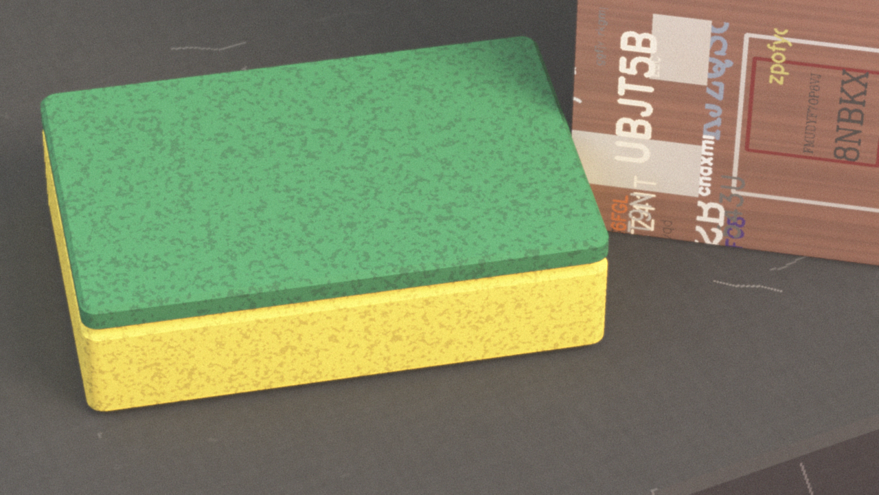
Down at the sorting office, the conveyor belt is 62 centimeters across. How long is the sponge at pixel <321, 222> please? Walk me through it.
Depth: about 70.2 cm
Endpoints: (59, 255), (588, 182)
Apparent span = sqrt((588 - 59)^2 + (255 - 182)^2) = 534 px
Focal length: about 3510 px
Real span = depth * apparent span / focal length = 70.2 * 534 / 3510 = 10.7 cm
